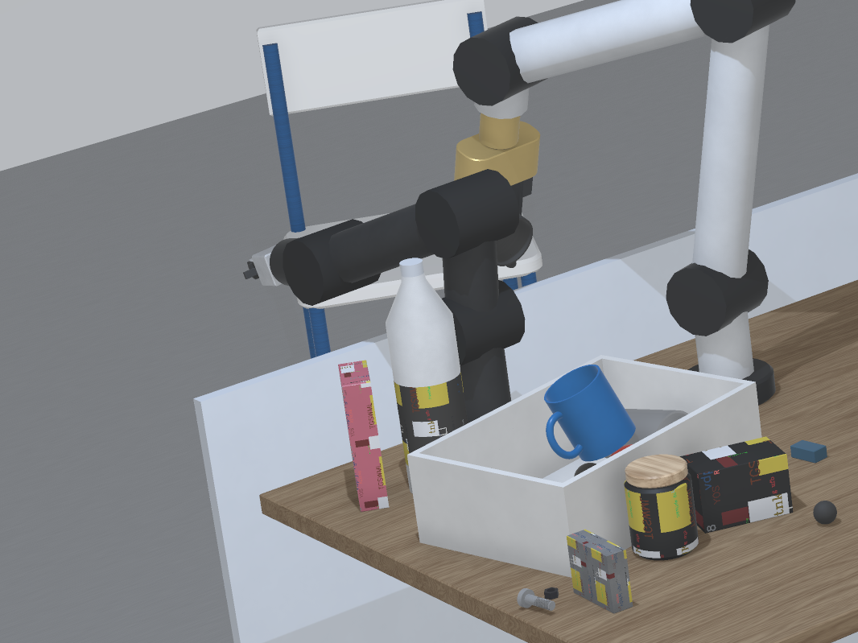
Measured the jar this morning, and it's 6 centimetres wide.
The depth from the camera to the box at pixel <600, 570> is 306 centimetres.
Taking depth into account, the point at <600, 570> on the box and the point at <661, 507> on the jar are 11 centimetres apart.
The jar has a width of 6 centimetres.
